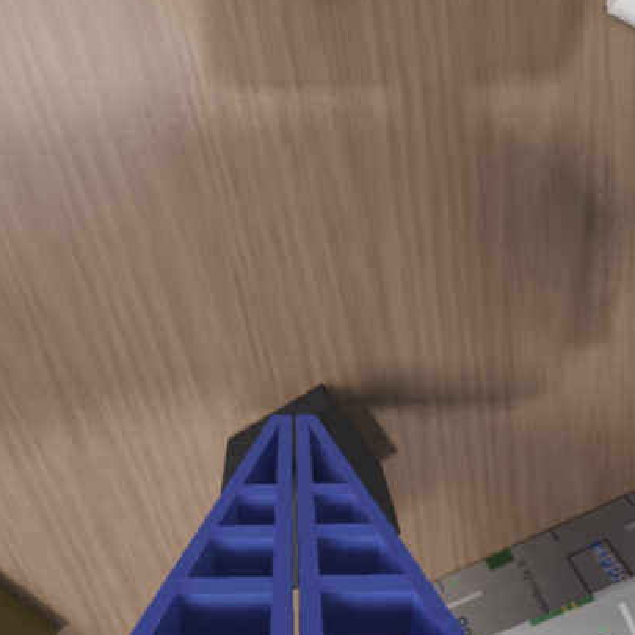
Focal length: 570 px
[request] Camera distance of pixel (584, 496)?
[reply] The range from the camera to pixel (584, 496) is 16 cm.
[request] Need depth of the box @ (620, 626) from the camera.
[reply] The depth of the box @ (620, 626) is 14.6 cm.
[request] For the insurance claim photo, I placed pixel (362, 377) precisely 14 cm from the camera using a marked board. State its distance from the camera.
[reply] Measured from the camera, pixel (362, 377) is 14 cm away.
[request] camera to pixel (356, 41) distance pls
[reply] The camera sees pixel (356, 41) at a depth of 11.3 cm.
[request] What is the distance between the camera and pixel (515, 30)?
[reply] Pixel (515, 30) is at a depth of 11.4 cm.
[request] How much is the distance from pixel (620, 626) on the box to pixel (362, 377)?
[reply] Pixel (620, 626) on the box and pixel (362, 377) are 9.1 cm apart.
